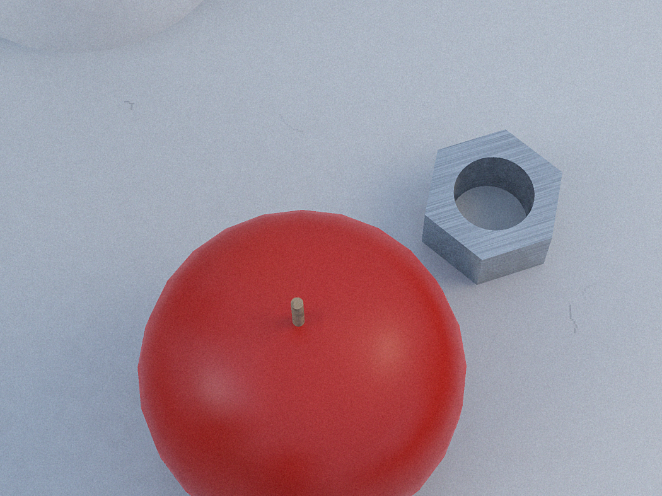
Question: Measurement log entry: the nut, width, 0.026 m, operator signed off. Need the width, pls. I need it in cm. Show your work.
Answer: True span ≈ 2.6 cm (from the question)
No estimate is needed, so the answer is 2.6 cm.
